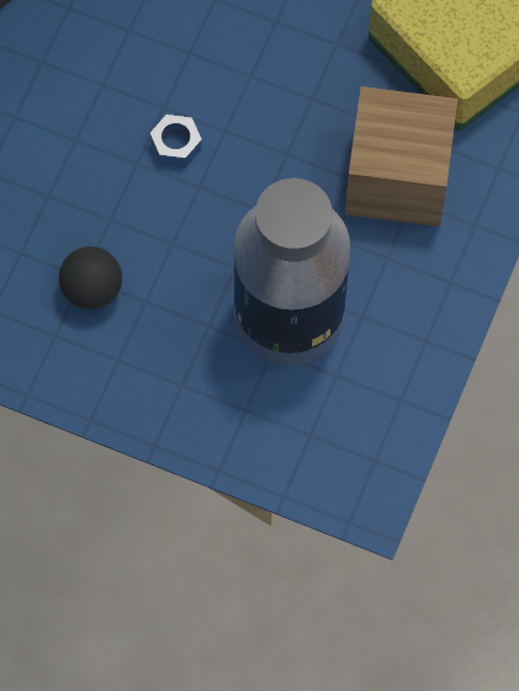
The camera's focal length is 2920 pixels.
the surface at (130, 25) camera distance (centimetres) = 128
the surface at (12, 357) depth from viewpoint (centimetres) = 122.2
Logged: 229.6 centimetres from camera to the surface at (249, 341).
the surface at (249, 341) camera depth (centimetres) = 229.6
